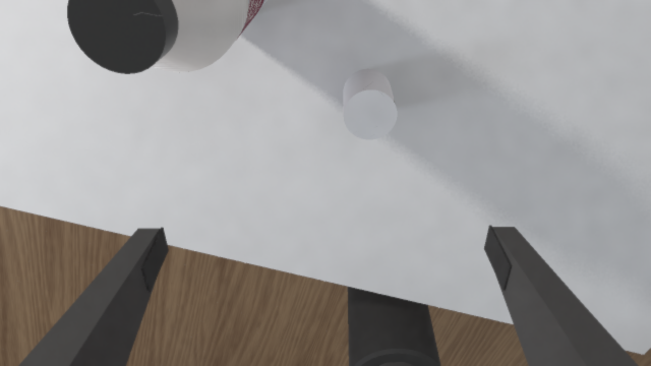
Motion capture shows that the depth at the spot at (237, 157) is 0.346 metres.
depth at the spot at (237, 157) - 0.346 metres
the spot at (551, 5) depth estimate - 0.285 metres
